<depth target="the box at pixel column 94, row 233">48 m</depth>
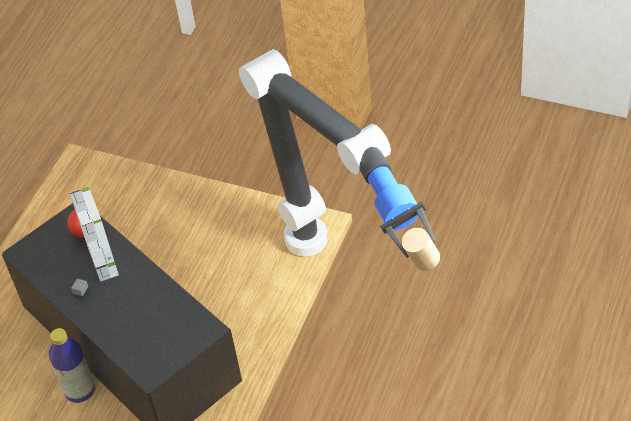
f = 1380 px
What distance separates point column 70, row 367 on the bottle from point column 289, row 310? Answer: around 0.47 m
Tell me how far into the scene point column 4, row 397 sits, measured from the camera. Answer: around 2.79 m
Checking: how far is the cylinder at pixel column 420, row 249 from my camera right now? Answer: around 2.43 m
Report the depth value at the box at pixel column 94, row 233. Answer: About 2.62 m, going by the photo. Is 48 m a typo?
